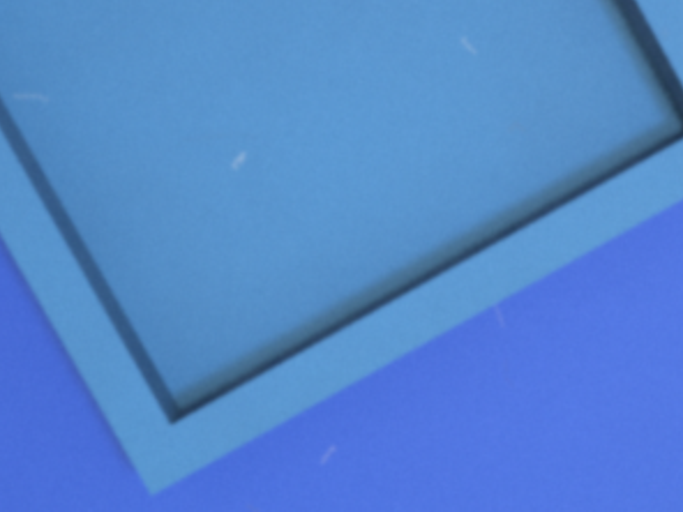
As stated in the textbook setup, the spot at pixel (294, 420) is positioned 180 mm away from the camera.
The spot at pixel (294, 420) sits 180 mm from the camera.
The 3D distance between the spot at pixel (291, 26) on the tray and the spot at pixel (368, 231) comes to 26 mm.
